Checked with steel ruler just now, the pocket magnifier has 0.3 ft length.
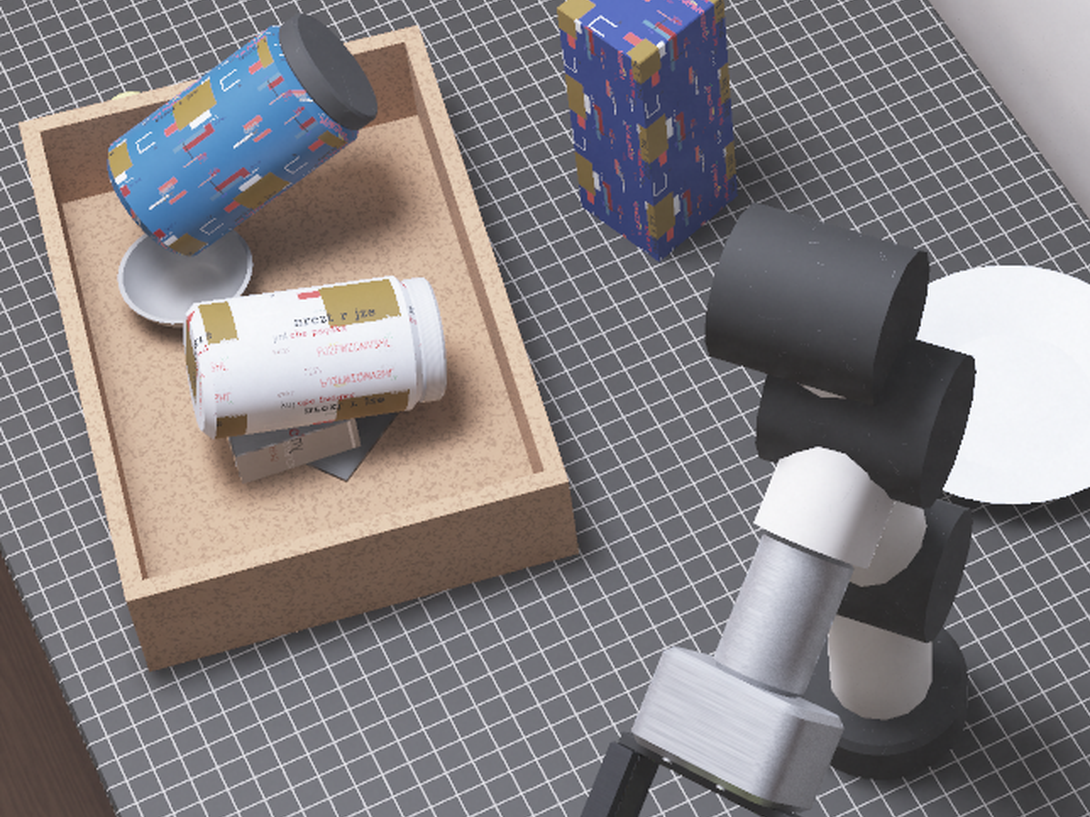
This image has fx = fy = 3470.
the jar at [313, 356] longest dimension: 0.5 ft
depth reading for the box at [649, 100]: 6.9 ft
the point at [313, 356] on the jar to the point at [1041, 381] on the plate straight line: 1.5 ft
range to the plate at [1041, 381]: 7 ft
